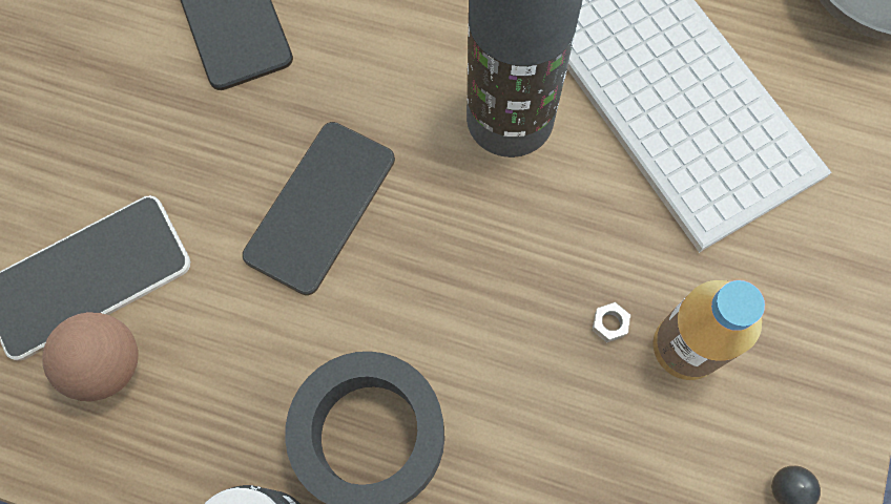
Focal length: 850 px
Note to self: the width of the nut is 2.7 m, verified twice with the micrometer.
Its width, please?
2.7 m can't be right. It looks like about 2.7 cm.
